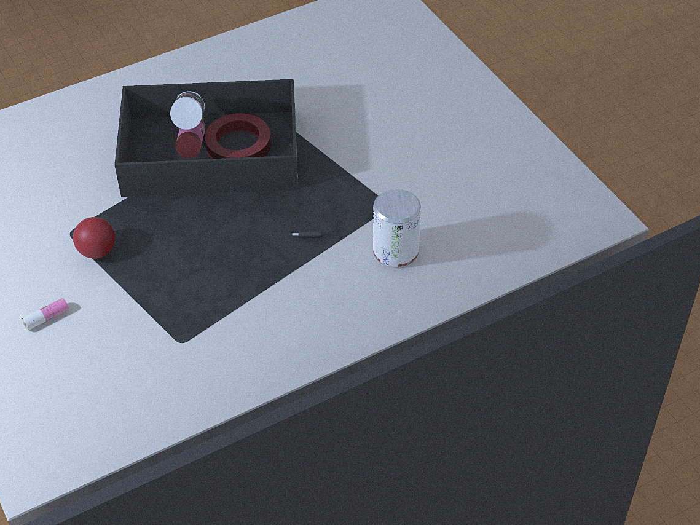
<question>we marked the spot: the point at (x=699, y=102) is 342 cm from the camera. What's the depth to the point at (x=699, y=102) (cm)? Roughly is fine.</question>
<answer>Using the given value, 342 cm.</answer>
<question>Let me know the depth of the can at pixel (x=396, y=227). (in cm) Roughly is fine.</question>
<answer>The depth is 190 cm.</answer>
